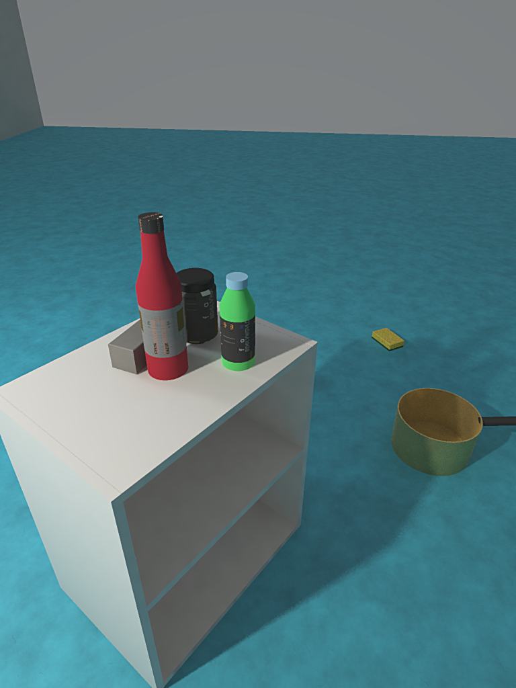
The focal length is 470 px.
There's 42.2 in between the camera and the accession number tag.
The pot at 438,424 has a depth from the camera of 51.1 in.
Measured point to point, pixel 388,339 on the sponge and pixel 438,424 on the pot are 15.6 in apart.
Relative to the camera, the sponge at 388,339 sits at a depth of 63.5 in.
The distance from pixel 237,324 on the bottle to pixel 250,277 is 56.8 in.
